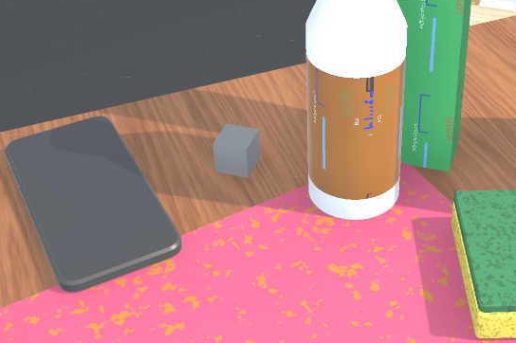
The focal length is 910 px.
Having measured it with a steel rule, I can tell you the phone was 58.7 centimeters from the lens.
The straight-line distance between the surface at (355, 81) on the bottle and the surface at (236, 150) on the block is 12.4 centimeters.
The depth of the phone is 58.7 centimeters.
